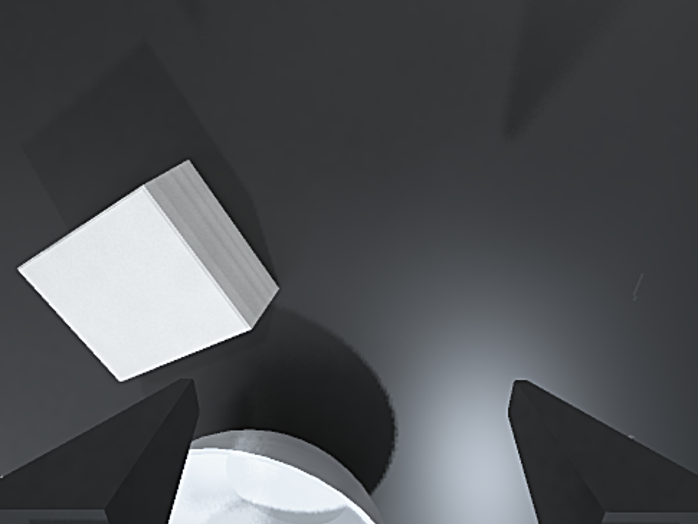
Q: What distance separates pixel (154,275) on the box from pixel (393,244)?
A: 77 millimeters
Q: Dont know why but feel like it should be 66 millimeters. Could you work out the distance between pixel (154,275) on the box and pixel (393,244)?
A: 77 millimeters
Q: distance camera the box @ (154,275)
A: 151 millimeters
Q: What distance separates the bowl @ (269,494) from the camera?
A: 233 millimeters
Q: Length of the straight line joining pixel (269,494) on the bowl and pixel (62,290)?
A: 139 millimeters
